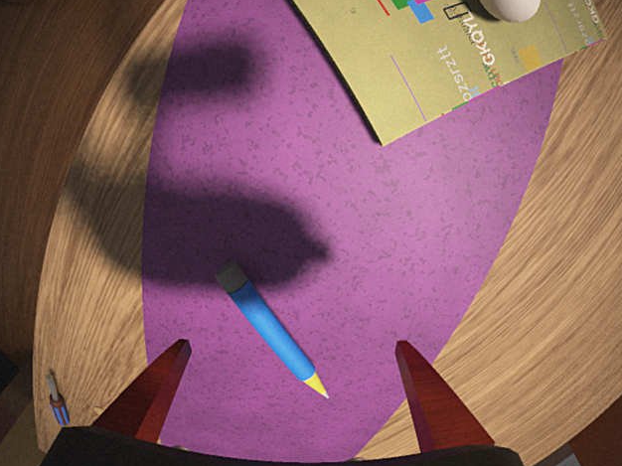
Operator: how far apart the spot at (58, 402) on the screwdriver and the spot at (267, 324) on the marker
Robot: 34.1 cm
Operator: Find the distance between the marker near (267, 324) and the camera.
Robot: 16.1 cm
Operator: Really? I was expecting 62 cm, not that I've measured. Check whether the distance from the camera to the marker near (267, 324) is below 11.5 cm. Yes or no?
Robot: No
